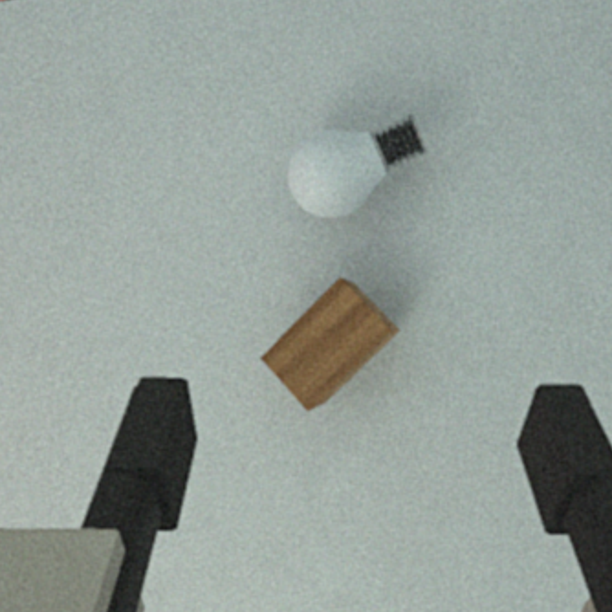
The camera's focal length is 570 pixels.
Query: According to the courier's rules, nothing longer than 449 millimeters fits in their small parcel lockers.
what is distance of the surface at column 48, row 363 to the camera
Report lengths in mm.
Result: 271 millimeters.
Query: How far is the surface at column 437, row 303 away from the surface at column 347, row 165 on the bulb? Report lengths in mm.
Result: 65 millimeters.
